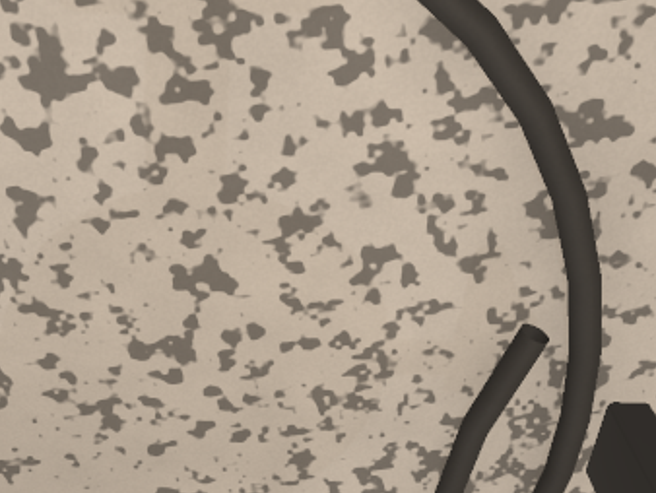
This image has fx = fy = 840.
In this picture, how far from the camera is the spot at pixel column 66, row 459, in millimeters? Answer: 203 mm.
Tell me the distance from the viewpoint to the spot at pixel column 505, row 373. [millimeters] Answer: 193 mm.
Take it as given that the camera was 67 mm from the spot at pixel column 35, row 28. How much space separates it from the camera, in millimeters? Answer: 67 mm.
